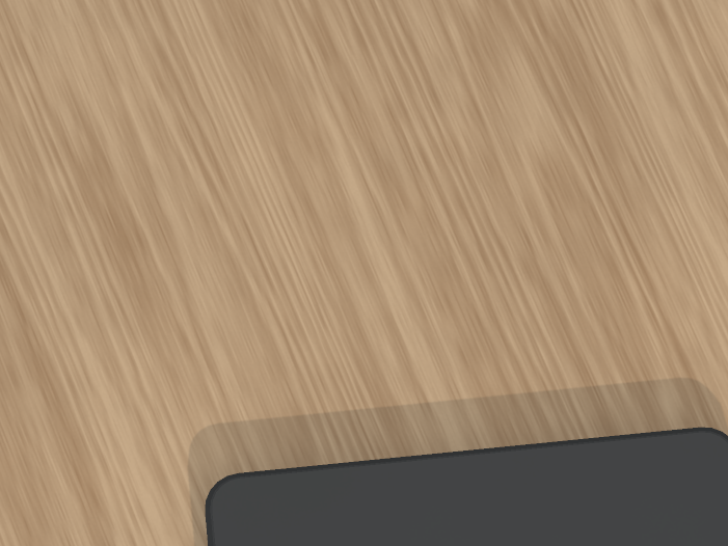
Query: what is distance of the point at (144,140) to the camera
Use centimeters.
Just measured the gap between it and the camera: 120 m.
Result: Roughly 120.7 centimeters. The 120 m figure must have the wrong number or unit.
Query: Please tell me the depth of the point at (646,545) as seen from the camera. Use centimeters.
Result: 115.6 centimeters.
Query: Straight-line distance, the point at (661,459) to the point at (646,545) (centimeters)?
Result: 2.4 centimeters.
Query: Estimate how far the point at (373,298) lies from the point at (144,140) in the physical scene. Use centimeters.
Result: 7.8 centimeters.
